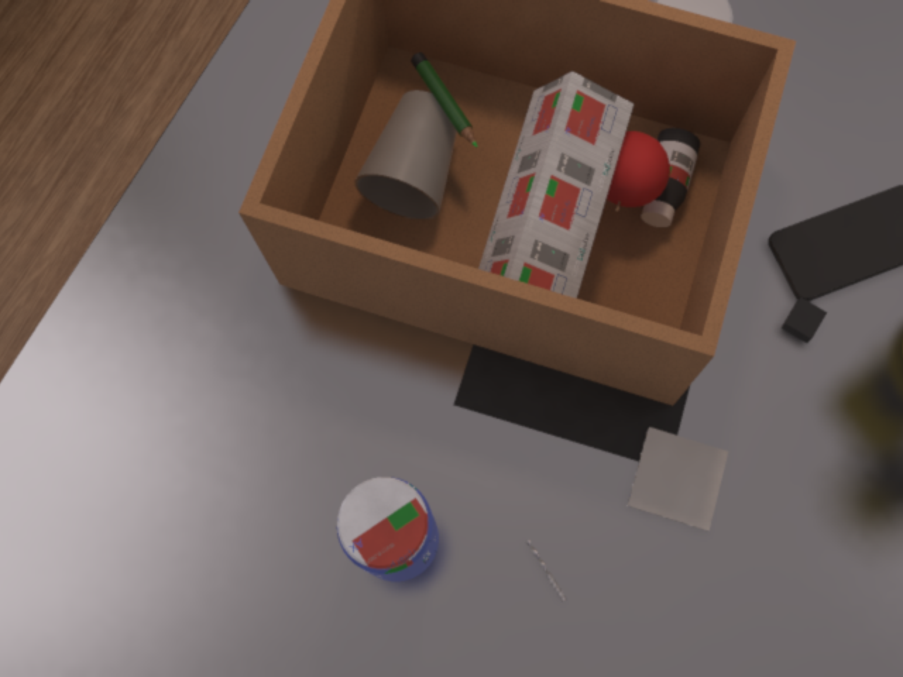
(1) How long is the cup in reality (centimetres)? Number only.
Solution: 11.4
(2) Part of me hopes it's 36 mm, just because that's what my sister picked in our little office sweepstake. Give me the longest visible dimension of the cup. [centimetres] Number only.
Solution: 11.4
